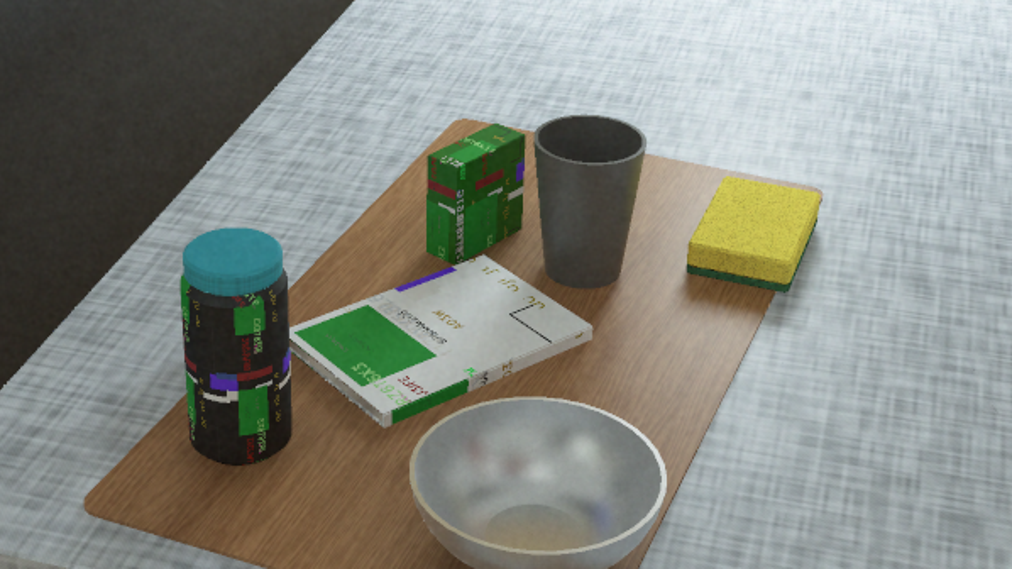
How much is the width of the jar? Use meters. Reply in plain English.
About 0.06m across.
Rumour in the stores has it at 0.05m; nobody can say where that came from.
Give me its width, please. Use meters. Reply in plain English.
roughly 0.06m
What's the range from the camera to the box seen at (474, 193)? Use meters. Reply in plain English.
It's about 1.26m away.
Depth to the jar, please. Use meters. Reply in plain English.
About 1.011m from the camera.
